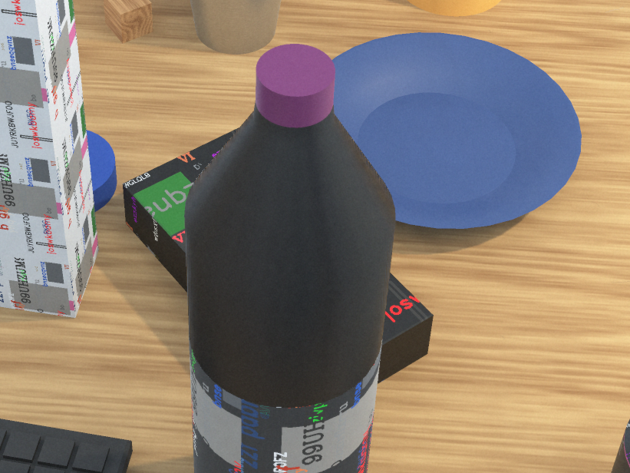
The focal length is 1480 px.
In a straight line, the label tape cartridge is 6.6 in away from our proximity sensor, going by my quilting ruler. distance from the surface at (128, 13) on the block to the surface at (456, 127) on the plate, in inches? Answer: 9.5 in
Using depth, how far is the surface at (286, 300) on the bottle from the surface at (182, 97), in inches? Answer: 17.2 in
